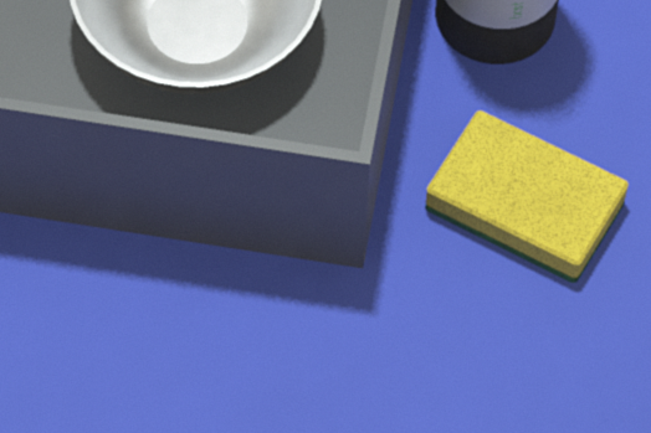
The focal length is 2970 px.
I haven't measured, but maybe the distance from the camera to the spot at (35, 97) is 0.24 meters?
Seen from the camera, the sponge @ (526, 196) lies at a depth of 1.77 meters.
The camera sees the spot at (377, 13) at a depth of 1.86 meters.
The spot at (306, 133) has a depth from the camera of 1.82 meters.
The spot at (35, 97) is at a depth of 1.82 meters.
